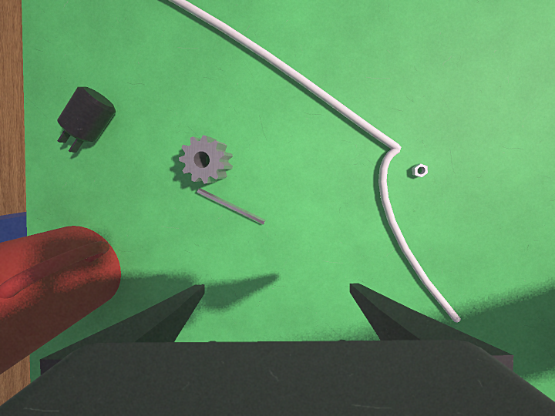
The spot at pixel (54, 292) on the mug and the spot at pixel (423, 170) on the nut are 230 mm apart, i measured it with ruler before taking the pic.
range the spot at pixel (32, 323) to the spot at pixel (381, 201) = 207 mm
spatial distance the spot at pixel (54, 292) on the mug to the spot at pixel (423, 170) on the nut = 230 mm
